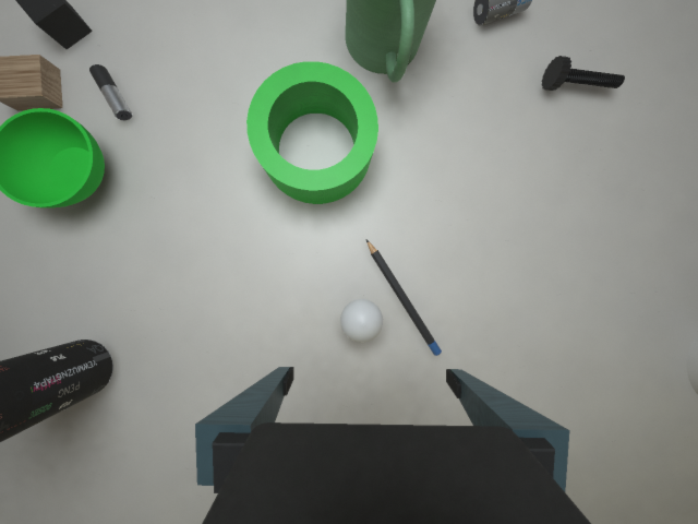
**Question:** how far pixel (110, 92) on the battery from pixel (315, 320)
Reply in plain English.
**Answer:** Just about 28.9 centimetres.

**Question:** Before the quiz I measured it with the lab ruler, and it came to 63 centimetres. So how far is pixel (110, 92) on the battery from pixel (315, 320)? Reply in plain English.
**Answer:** The stated value is 63 centimetres.

